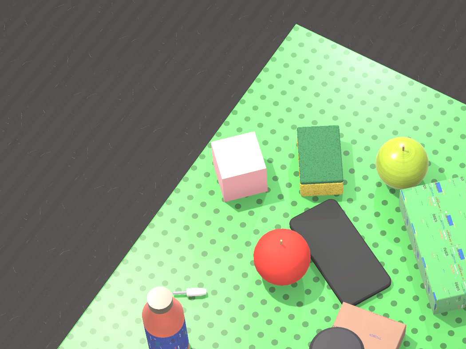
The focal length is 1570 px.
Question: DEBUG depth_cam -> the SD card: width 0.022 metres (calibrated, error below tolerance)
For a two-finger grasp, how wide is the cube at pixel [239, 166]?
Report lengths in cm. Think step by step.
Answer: Depth ≈ 204.4 cm
Edge pixels: (215, 172), (263, 160)
Apparent span = √((263 - 215)² + (172 - 160)²) = 49 px
Real span = depth × apparent span / focal length = 204.4 × 49 / 1570 = 6.4 cm
